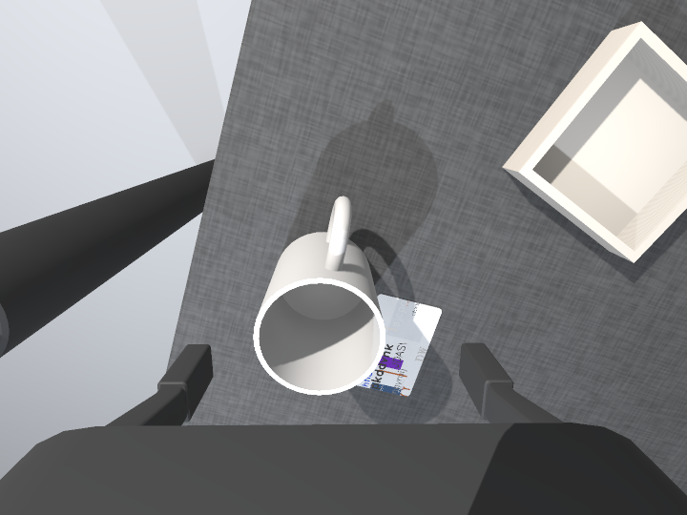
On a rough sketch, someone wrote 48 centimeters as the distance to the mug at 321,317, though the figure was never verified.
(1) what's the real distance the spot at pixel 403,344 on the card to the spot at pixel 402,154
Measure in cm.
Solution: 15.2
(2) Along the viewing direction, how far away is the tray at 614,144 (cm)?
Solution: 29
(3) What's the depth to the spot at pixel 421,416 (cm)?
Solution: 36.3
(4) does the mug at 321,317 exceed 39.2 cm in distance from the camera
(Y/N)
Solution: N
